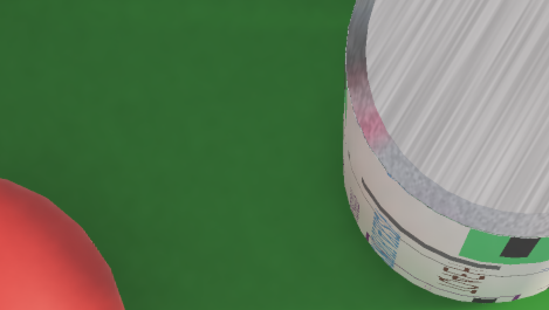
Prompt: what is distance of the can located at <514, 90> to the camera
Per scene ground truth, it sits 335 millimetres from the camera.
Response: 335 millimetres

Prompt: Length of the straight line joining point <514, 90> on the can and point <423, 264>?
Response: Roughly 77 millimetres

